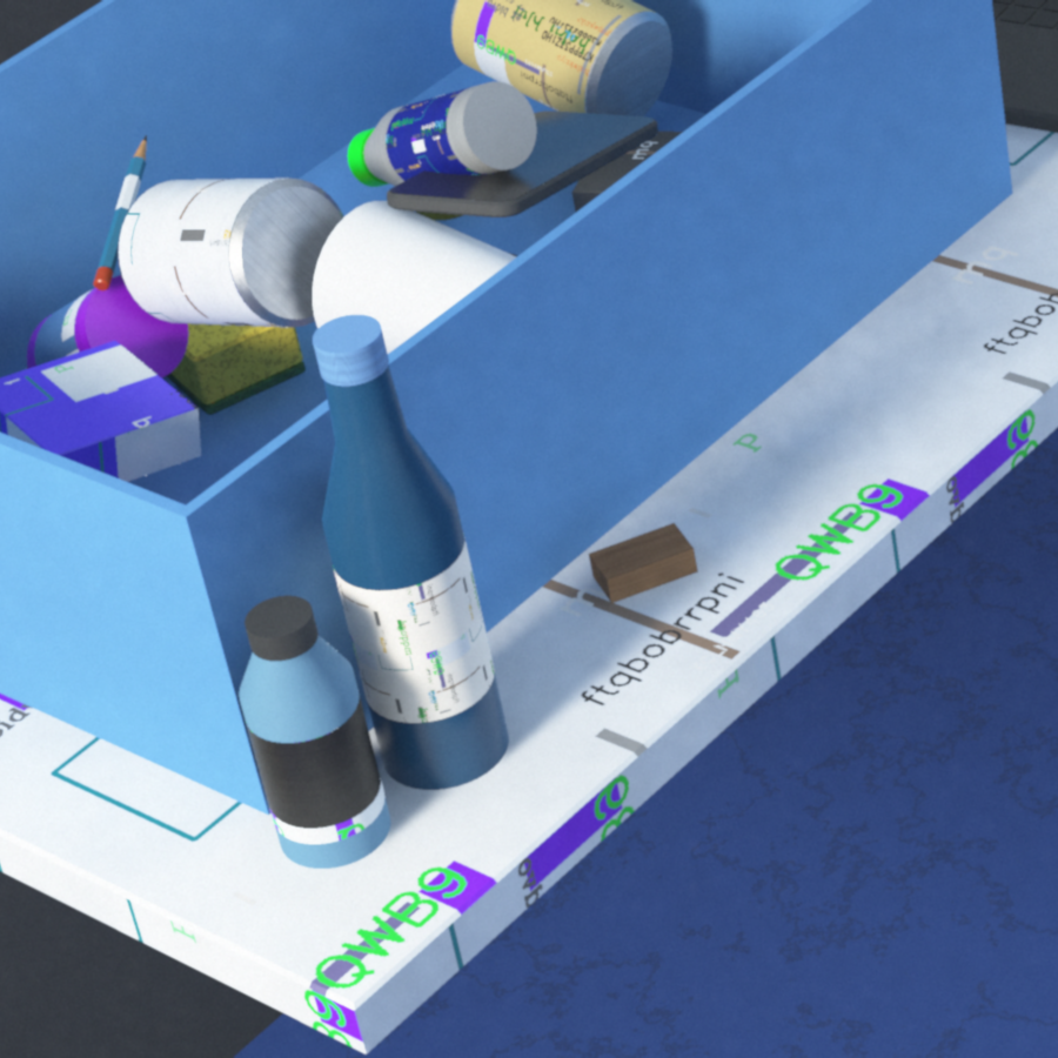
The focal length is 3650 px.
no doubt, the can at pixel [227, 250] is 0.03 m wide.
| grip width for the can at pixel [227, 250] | 0.03 m. |
